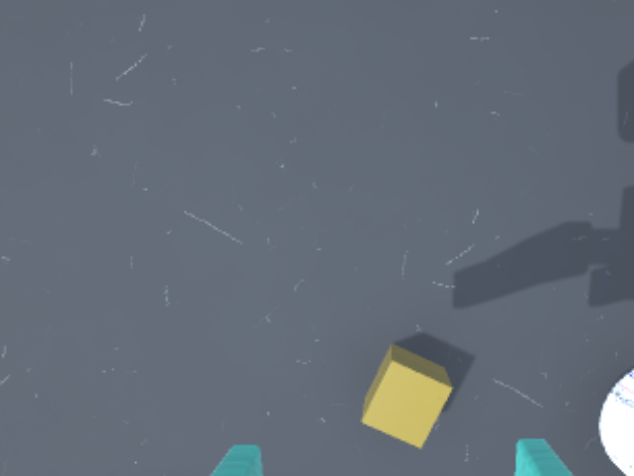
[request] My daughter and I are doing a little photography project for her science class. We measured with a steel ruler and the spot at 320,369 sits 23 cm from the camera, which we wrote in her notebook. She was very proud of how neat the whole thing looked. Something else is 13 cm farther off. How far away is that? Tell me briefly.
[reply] Going by the figure you gave, it's 36 cm.
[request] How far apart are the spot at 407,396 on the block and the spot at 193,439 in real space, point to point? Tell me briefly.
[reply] I get 13.4 cm.
